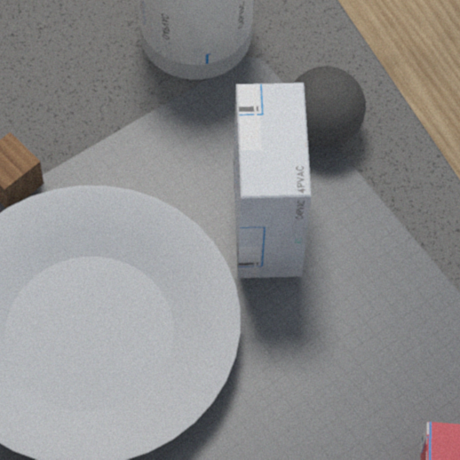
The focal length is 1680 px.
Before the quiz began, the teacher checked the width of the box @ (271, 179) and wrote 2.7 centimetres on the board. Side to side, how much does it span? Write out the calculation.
Real span ≈ 2.7 cm (as stated)
Answer: 2.7 cm
